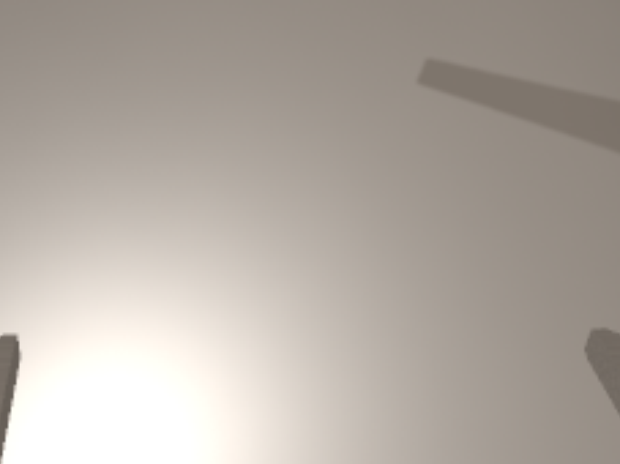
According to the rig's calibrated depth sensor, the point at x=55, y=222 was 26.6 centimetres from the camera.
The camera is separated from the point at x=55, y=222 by 26.6 centimetres.
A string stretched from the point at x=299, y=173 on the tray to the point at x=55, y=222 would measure 8.2 centimetres.
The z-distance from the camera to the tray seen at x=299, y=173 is 25.3 centimetres.
